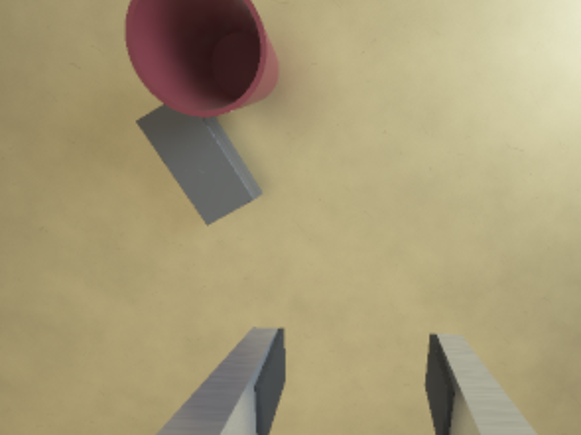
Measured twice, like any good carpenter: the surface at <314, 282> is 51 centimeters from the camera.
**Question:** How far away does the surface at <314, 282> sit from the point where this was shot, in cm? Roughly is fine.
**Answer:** 51 centimeters.

